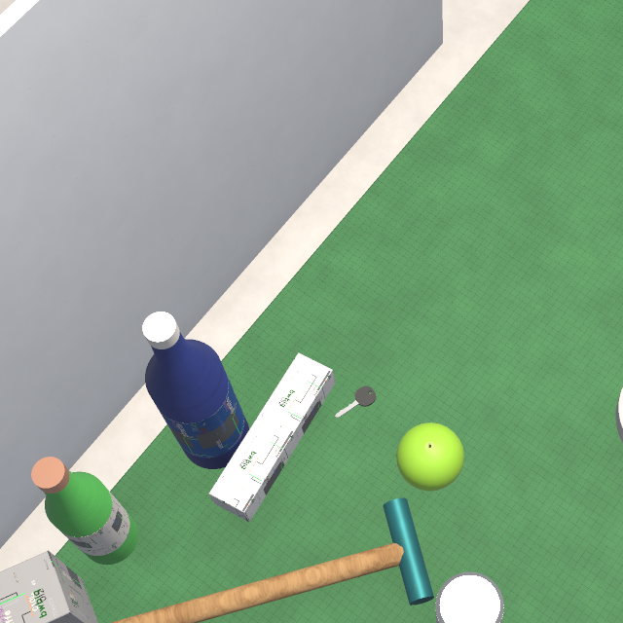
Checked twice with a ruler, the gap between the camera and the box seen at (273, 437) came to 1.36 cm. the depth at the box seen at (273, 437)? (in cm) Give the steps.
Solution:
1.36 cm can't be right, so I'll go by the picture.
Actual span ≈ 18.7 cm
Endpoints: (228, 509), (317, 363)
Span in the image = √((317 - 228)² + (509 - 363)²) = 171 px
Focal length ≈ 1250 px
Depth = focal length · actual span / span in the image = 1250 · 18.7 / 171 = 136.7 cm
